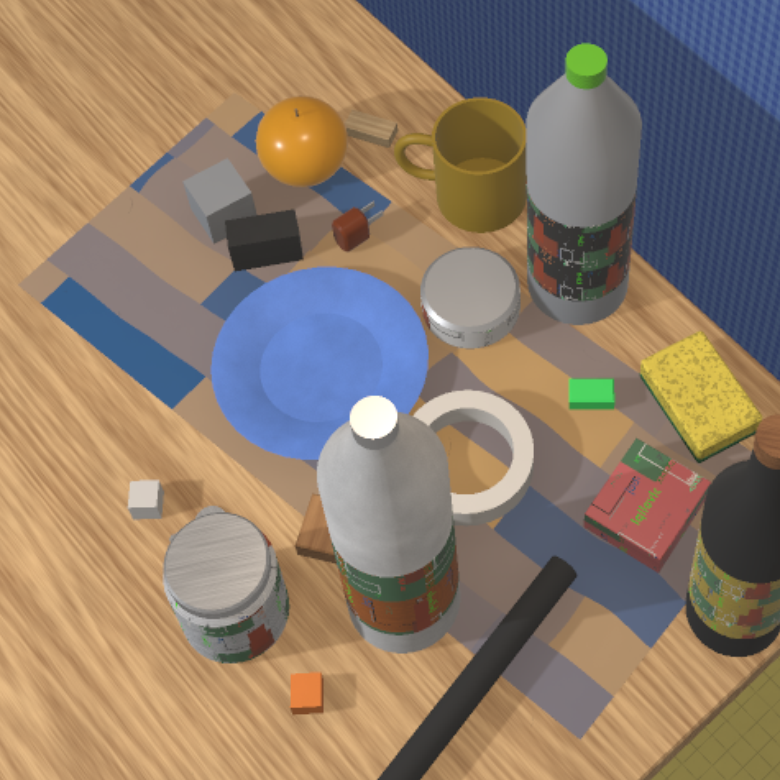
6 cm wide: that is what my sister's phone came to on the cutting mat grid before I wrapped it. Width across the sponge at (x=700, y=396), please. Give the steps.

Depth ≈ 139.9 cm
Edge pixels: (667, 417), (731, 375)
Apparent span = √((731 - 667)² + (417 - 375)²) = 77 px
Focal length ≈ 1710 px
Real span = depth × apparent span / focal length = 139.9 × 77 / 1710 = 6.3 cm
